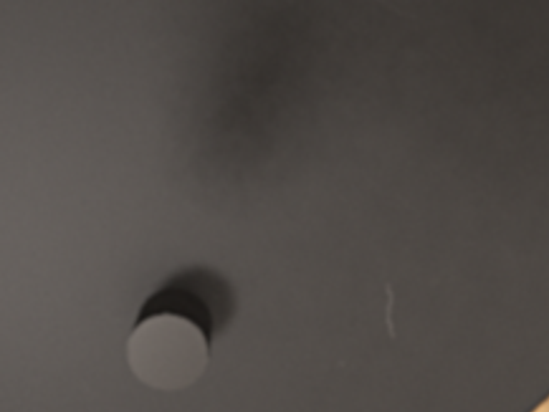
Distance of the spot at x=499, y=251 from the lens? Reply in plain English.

It's 224 mm away.

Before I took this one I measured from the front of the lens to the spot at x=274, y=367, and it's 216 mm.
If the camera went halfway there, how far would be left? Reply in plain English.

It works out to 108 mm.

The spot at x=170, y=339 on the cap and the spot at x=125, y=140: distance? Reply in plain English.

Straight line: 41 mm.

